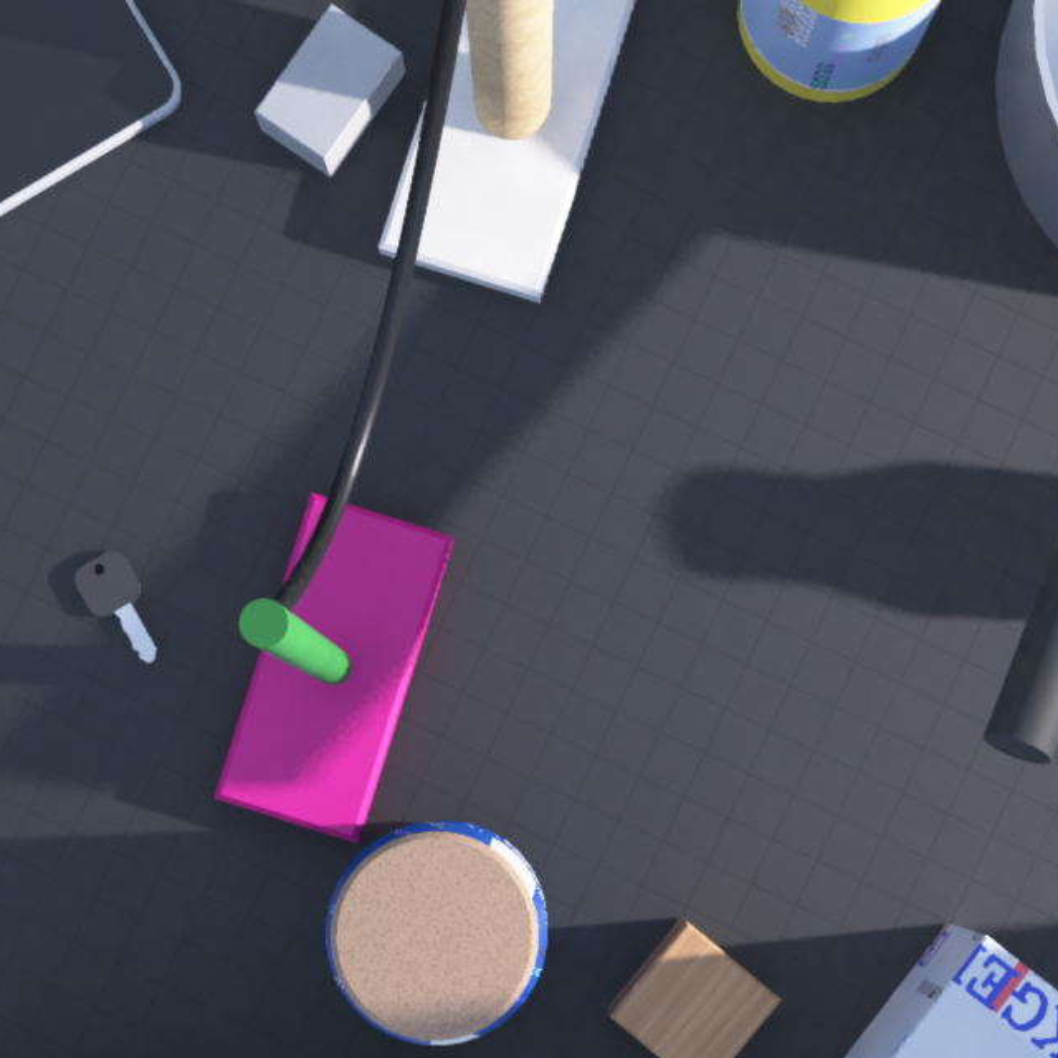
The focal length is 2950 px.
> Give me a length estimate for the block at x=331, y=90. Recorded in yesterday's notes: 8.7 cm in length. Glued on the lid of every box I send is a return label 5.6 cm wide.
8.7 cm
